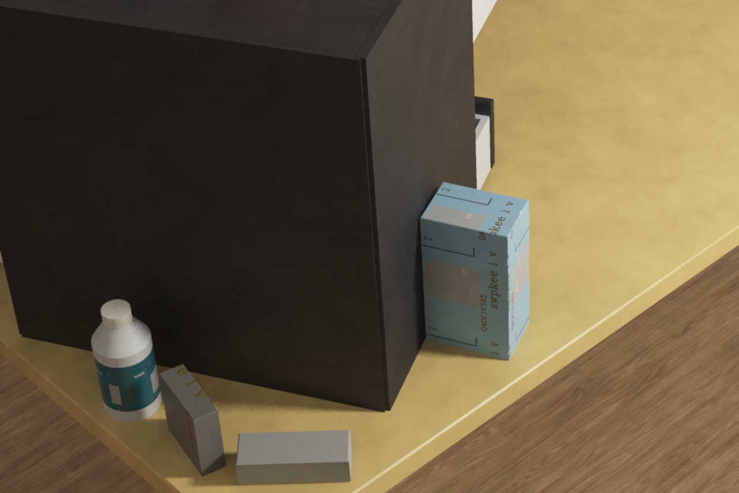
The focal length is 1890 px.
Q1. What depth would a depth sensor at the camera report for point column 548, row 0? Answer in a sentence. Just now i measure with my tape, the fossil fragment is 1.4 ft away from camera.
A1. The camera is 8.3 ft from point column 548, row 0.

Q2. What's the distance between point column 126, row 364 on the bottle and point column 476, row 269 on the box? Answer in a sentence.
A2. It's about 1.2 ft.

